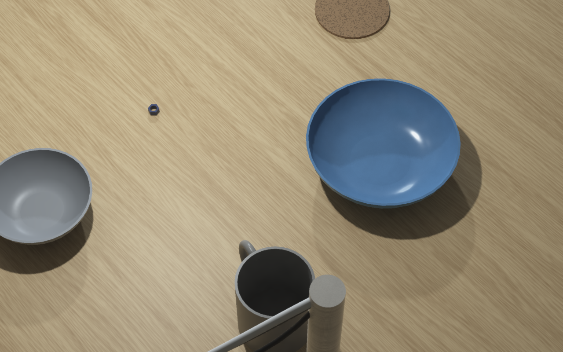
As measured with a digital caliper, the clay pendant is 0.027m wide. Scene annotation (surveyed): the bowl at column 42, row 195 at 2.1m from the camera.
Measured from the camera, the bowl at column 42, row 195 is 2.1m away.
